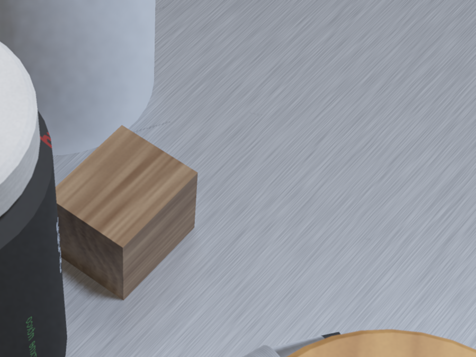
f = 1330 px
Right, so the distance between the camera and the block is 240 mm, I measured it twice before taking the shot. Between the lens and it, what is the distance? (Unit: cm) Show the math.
Depth = 24.0 cm, as given
So the depth is 24.0 cm.
